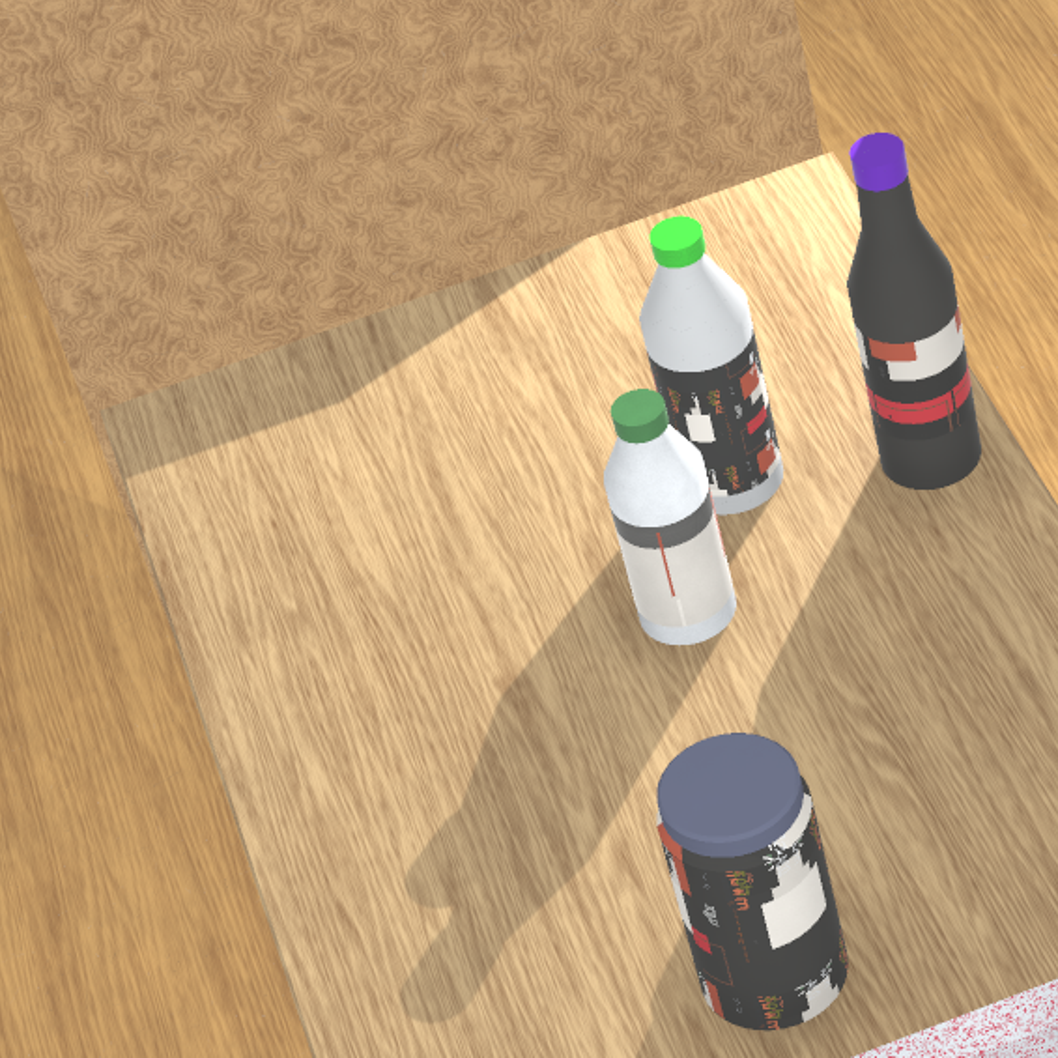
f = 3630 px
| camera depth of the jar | 5.8 feet |
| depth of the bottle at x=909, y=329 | 6.7 feet |
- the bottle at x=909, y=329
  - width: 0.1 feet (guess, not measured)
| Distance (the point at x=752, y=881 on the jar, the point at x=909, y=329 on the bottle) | 1.3 feet |
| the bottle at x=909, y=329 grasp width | 0.2 feet |
